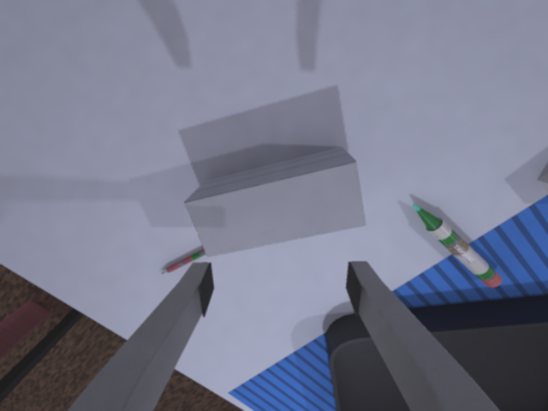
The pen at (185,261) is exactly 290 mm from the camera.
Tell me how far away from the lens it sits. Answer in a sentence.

The scene depth at the pen at (185,261) is 290 mm.

